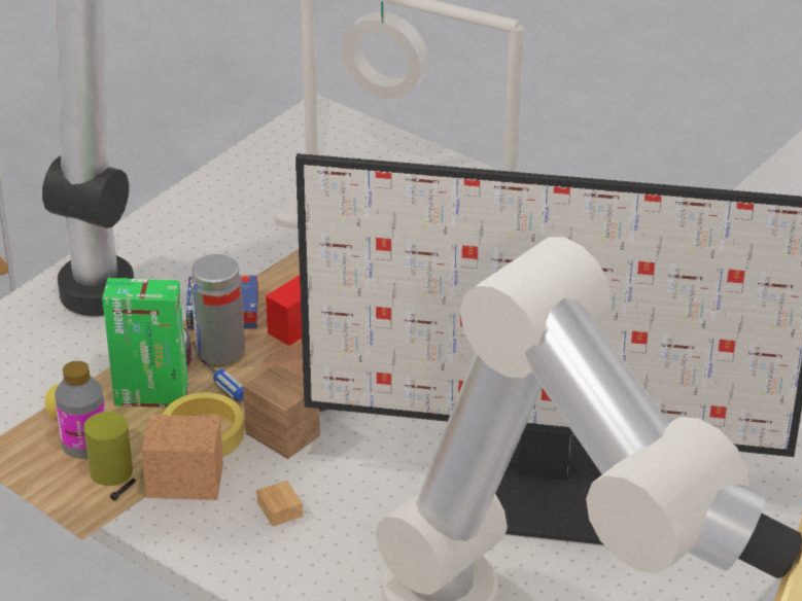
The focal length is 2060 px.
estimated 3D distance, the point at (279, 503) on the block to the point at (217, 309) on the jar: 0.28 meters
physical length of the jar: 0.14 meters
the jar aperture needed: 0.06 meters
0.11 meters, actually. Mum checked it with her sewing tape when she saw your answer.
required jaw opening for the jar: 0.11 meters
